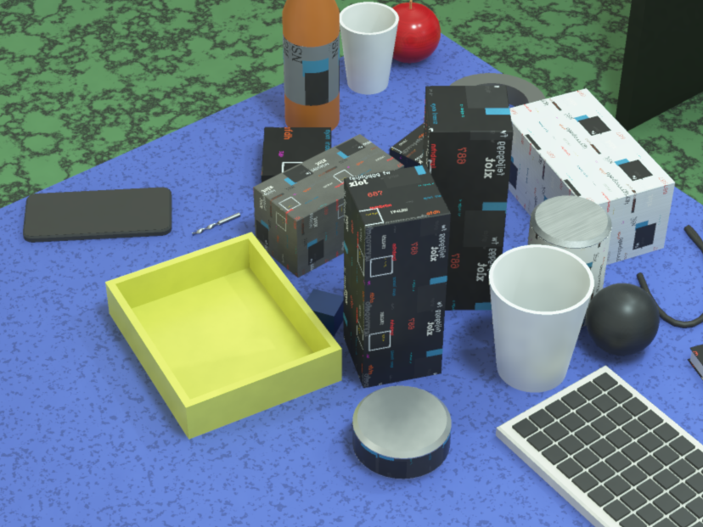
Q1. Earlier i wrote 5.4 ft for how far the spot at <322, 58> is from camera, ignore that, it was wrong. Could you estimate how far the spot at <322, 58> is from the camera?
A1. 5.5 ft.

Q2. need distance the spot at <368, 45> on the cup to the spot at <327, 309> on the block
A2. 1.2 ft.

